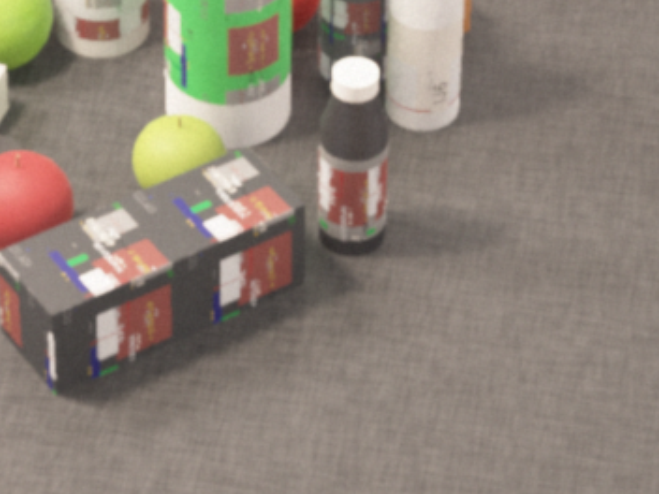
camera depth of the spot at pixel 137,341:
2.2 m
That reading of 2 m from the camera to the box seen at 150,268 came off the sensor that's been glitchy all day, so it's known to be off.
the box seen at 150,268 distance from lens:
2.2 m
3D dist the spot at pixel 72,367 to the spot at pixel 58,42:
0.4 m
